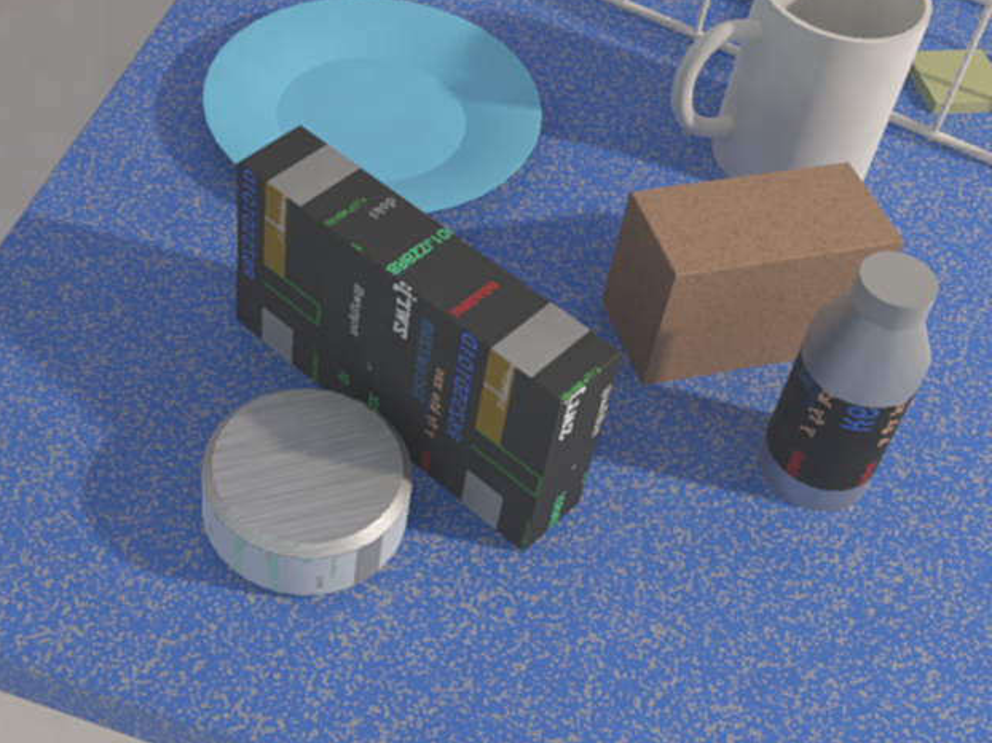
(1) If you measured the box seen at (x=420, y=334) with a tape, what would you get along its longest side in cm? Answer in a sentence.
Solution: The longest visible dimension of the box seen at (x=420, y=334) is 18.9cm.
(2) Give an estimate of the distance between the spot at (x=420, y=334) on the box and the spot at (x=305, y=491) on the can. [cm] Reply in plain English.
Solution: Straight-line distance, the spot at (x=420, y=334) on the box to the spot at (x=305, y=491) on the can: 7.7cm.
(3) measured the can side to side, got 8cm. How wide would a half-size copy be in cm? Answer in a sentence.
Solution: That comes to 4cm.
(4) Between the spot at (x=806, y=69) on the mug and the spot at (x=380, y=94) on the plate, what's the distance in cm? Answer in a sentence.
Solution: The segment joining the spot at (x=806, y=69) on the mug and the spot at (x=380, y=94) on the plate has a length of 21.7cm.
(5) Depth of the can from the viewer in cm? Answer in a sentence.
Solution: The distance between the lens and the can is 59.8cm.
